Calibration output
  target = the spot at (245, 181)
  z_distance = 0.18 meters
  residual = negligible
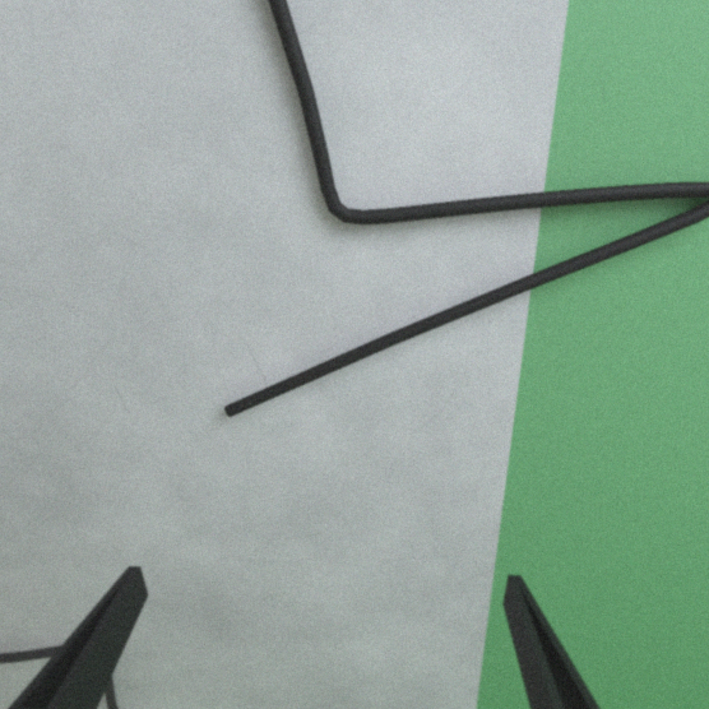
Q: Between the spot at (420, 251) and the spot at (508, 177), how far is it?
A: I get 0.044 meters.
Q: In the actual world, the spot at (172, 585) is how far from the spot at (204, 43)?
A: Straight line: 0.281 meters.
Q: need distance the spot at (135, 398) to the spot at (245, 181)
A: It comes to 0.116 meters.
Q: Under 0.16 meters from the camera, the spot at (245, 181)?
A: Nope
